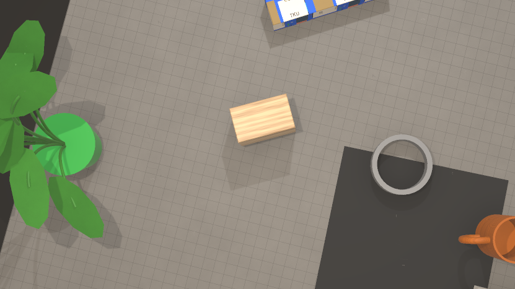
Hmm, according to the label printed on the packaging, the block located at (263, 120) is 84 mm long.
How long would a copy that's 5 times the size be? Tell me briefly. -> That would be 420 mm.
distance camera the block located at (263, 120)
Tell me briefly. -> 999 mm.
